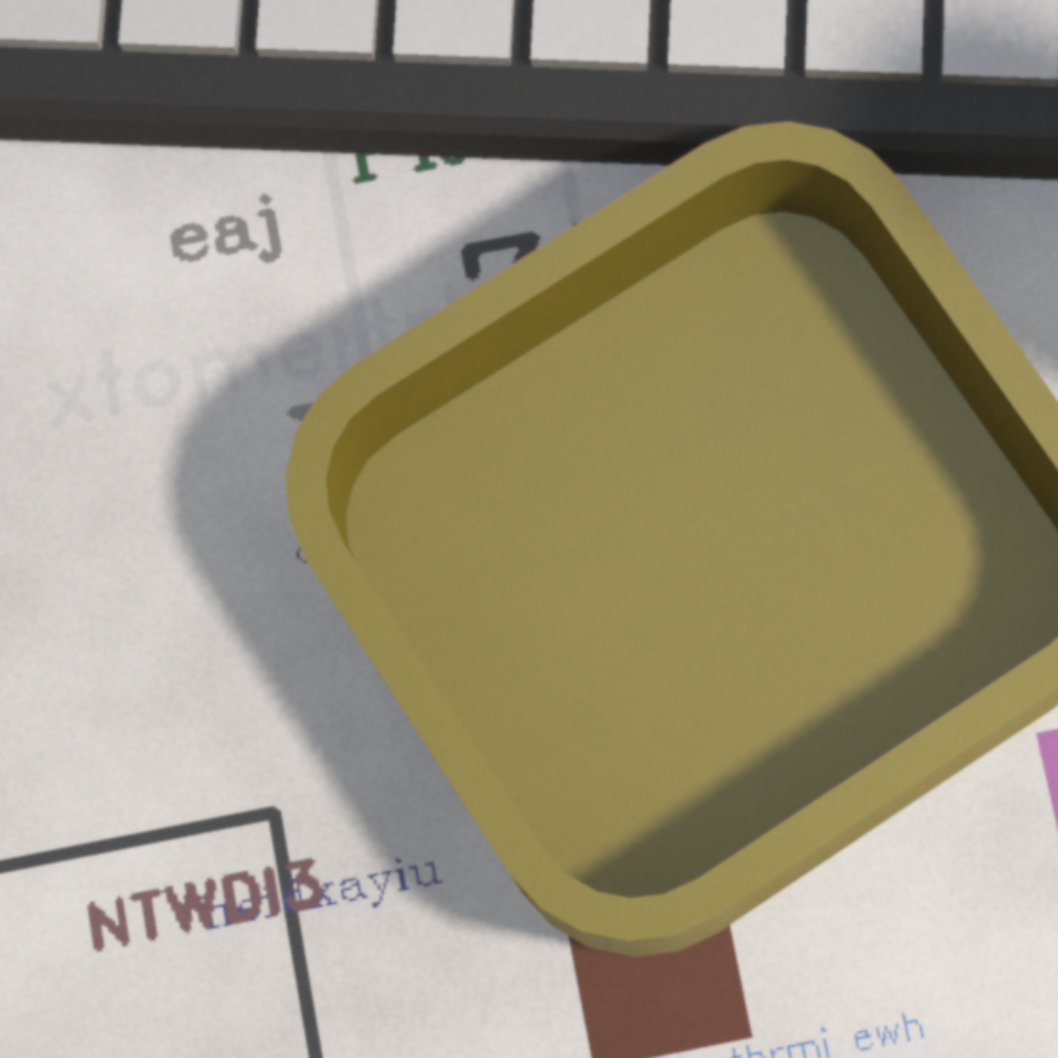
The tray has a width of 0.094 meters.
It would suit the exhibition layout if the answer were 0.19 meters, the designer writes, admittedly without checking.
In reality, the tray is 0.094 meters wide.
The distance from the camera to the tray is 0.416 meters.
